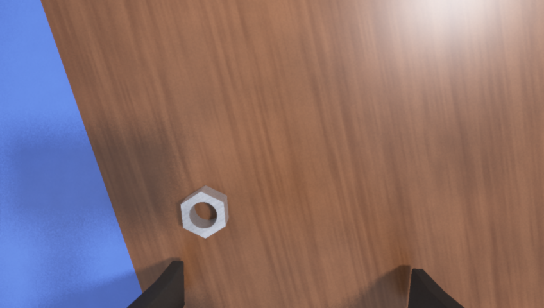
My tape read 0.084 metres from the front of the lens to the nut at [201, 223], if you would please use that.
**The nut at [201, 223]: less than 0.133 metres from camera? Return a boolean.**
true

